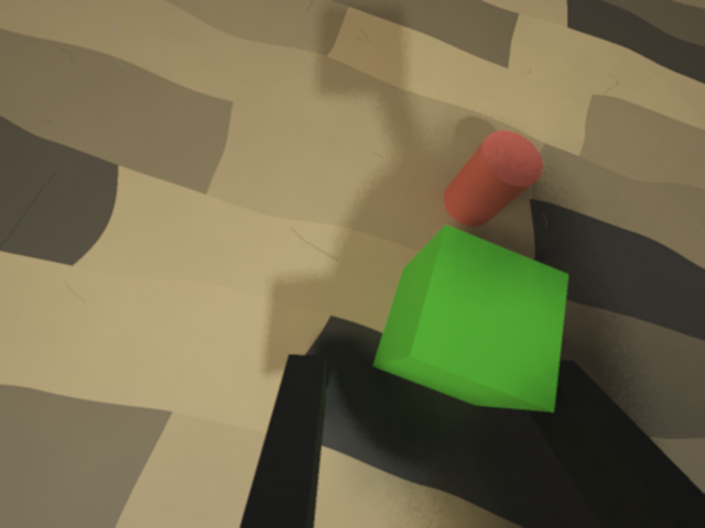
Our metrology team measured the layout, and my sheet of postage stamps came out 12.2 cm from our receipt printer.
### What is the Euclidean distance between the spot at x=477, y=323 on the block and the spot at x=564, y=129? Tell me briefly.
Looks like 16.3 cm.

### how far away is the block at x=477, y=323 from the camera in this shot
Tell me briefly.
About 10.4 cm from the camera.

